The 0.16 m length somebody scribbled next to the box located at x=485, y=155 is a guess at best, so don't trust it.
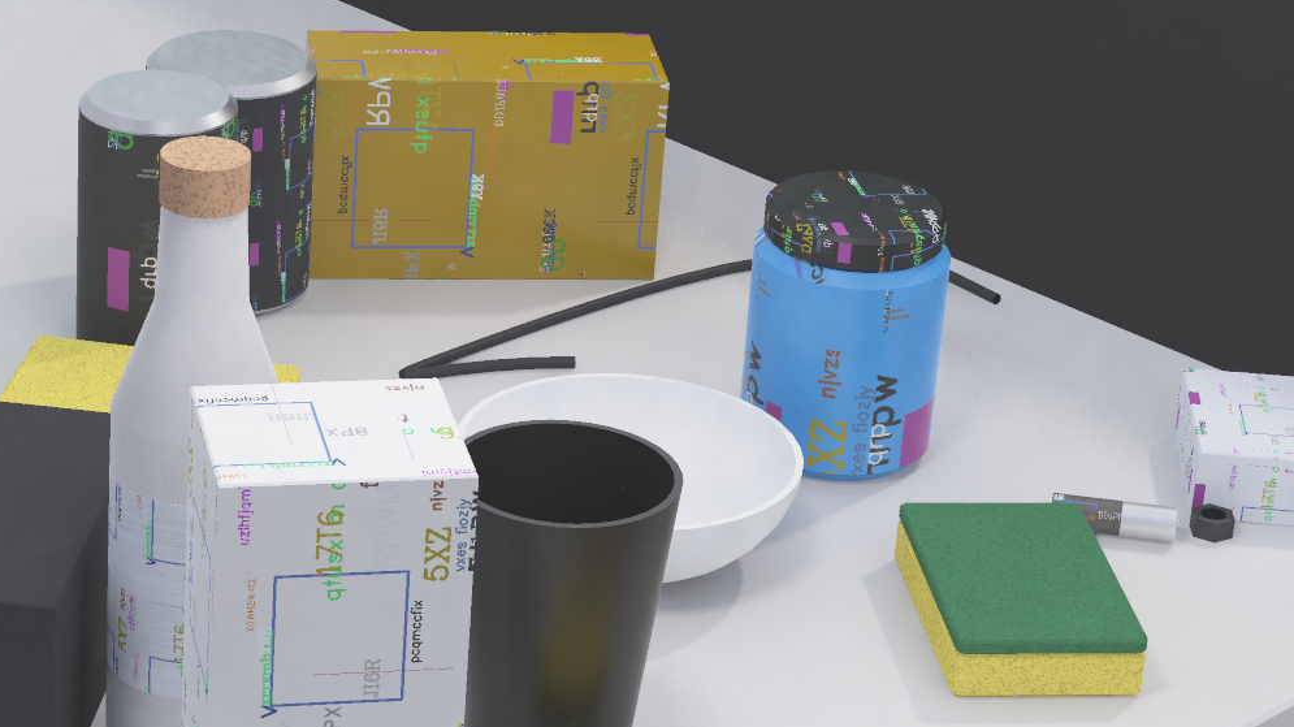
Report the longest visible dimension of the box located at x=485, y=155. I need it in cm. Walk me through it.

Depth ≈ 178.2 cm
Endpoints: (314, 154), (662, 154)
Apparent size = 662 - 314 = 348 px
Focal length ≈ 4010 px
Actual size = depth · apparent size / focal length = 178.2 · 348 / 4010 = 15.5 cm
